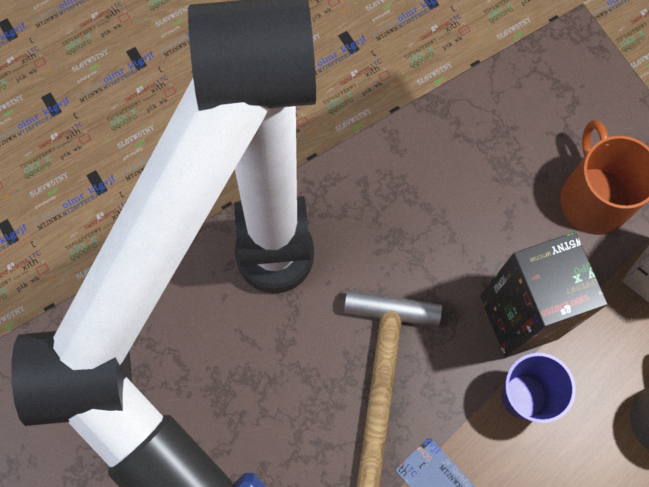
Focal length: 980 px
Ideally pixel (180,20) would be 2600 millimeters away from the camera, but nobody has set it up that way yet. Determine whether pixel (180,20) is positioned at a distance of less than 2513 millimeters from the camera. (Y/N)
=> Y
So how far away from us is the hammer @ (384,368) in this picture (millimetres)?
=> 1109
